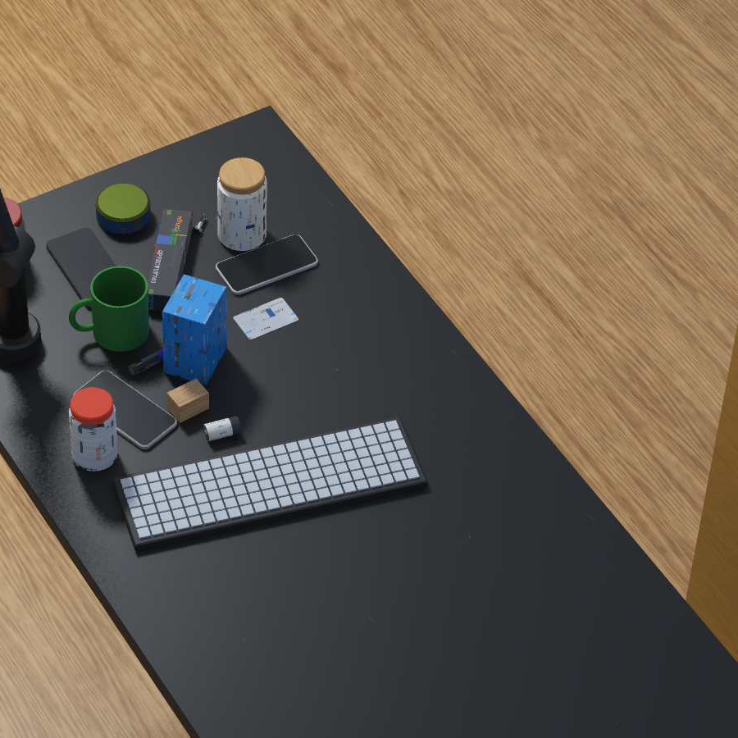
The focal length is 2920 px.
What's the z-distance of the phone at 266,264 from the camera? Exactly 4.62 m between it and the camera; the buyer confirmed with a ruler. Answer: 4.62 m
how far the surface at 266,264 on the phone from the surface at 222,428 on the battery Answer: 0.36 m
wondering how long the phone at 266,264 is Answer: 0.15 m
